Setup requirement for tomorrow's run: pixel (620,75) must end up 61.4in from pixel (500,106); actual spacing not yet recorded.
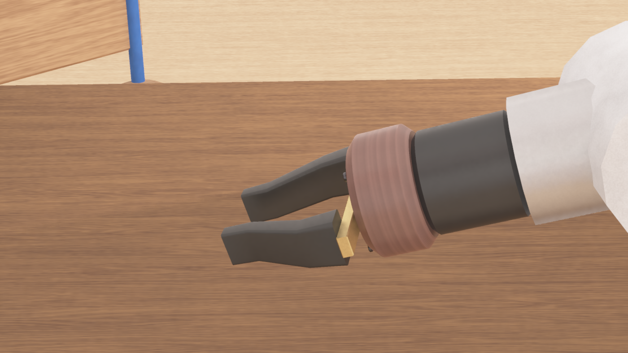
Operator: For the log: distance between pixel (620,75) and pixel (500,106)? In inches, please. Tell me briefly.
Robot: About 32.4in.
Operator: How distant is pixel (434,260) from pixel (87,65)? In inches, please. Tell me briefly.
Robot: 125.1in or so.
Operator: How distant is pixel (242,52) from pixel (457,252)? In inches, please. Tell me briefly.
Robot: About 125.4in, straight-line.
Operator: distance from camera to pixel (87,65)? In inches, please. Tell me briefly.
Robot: Approximately 153.3in.
